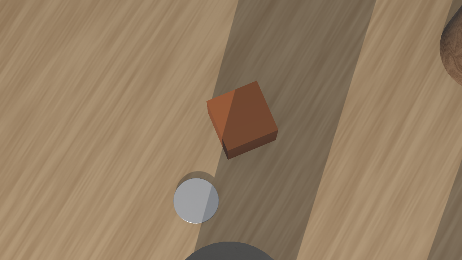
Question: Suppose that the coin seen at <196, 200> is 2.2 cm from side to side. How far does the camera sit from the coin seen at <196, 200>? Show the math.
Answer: True size ≈ 2.2 cm (from the question)
Endpoints: (173, 200), (218, 200)
Size in the image = 218 - 173 = 45 px
Focal length ≈ 870 px
Distance = focal length × true size / size in the image = 870 × 2.2 / 45 = 42.5 cm
